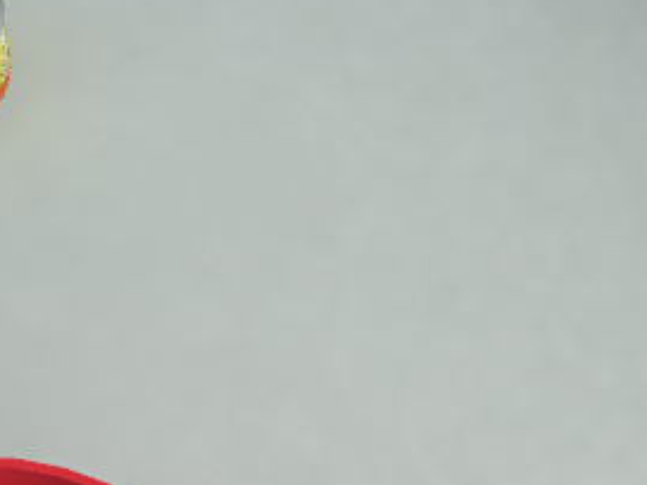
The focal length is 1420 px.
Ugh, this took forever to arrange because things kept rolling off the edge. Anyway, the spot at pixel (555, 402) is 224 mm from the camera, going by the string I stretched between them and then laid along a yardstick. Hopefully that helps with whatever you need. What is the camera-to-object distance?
The camera is 224 mm from the spot at pixel (555, 402).

